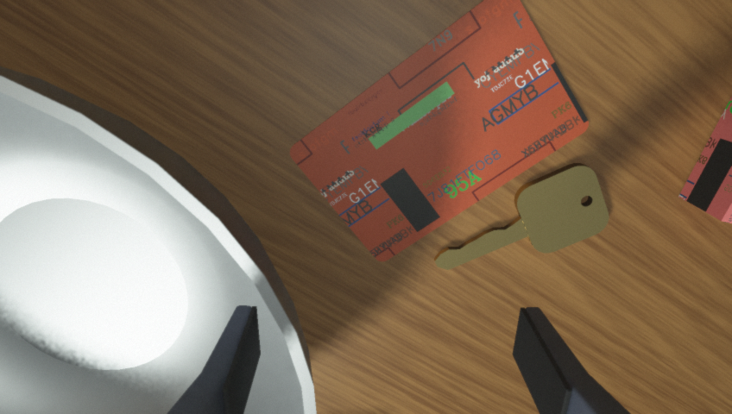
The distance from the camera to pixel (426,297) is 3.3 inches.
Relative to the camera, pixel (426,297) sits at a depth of 3.3 inches.
